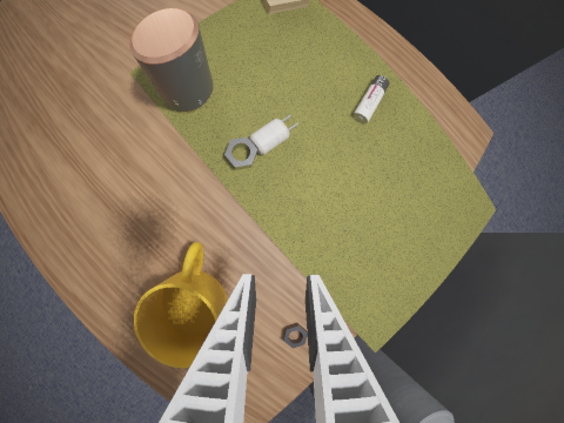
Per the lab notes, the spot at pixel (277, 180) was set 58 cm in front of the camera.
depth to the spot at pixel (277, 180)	58 cm
